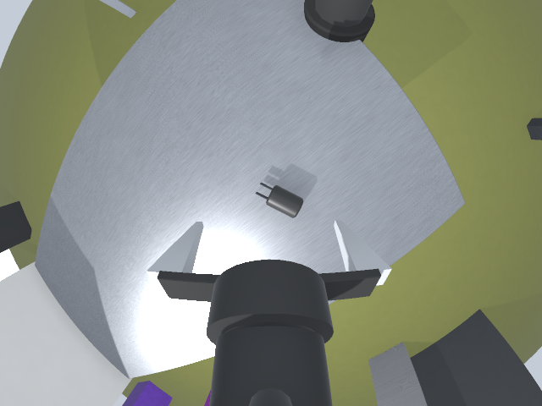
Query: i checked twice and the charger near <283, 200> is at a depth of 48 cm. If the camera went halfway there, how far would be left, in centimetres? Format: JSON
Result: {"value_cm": 24}
